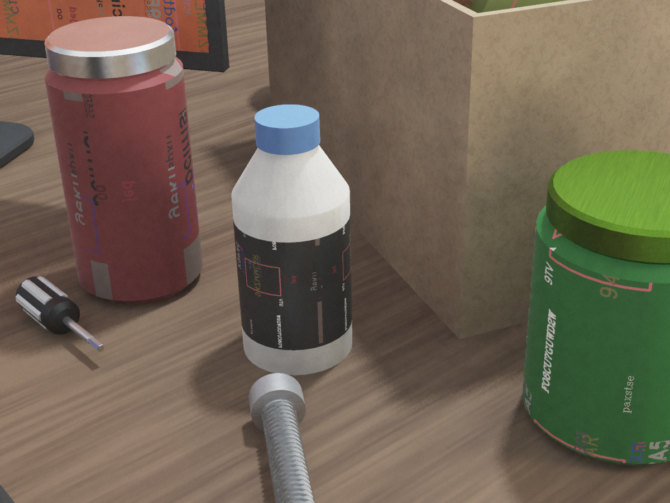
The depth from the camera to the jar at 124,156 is 517 mm.
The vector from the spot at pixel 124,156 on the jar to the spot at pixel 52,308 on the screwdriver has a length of 89 mm.
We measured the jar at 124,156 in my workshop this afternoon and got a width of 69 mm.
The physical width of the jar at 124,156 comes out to 69 mm.
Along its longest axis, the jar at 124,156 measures 156 mm.
